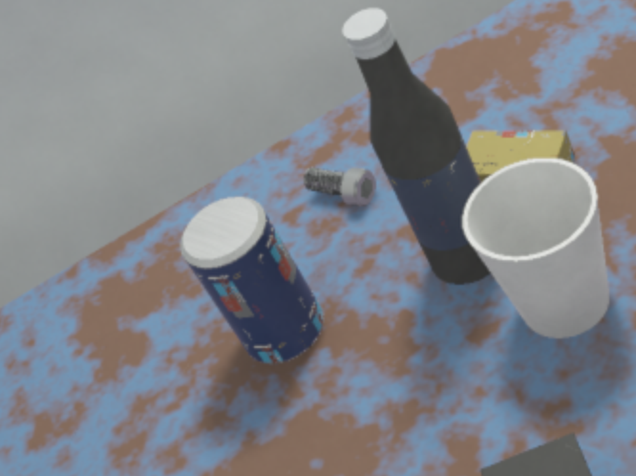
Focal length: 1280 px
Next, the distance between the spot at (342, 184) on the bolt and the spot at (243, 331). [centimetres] 16.3 centimetres
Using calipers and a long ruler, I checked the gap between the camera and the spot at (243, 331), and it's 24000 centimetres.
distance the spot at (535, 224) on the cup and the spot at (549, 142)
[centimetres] 10.3 centimetres
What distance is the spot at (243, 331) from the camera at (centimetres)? 24000 centimetres can't be right. It looks like about 94.6 centimetres.
